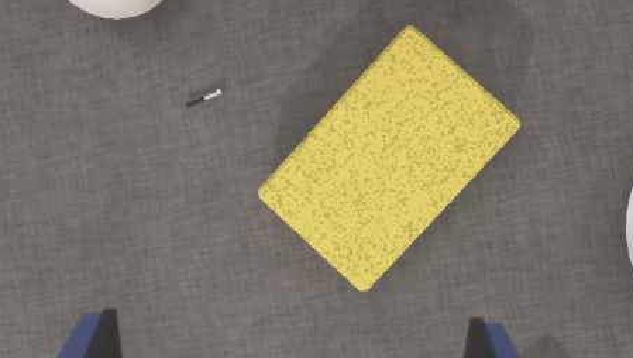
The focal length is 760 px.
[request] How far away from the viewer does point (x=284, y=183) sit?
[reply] Approximately 372 millimetres.
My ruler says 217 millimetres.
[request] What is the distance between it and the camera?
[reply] 217 millimetres.
